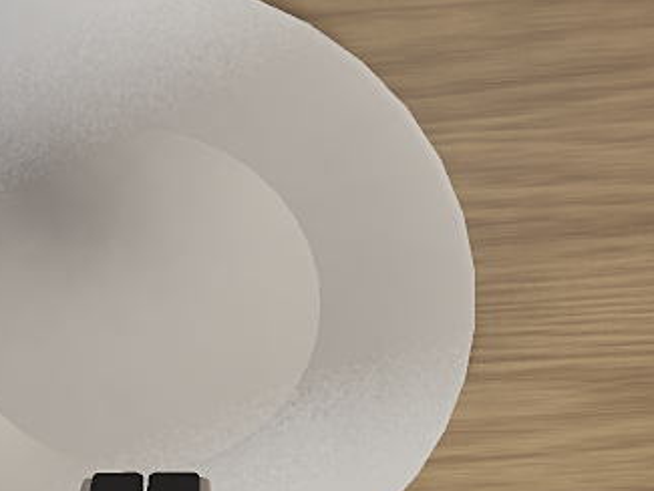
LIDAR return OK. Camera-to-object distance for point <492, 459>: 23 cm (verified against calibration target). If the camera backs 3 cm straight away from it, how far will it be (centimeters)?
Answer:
26 cm
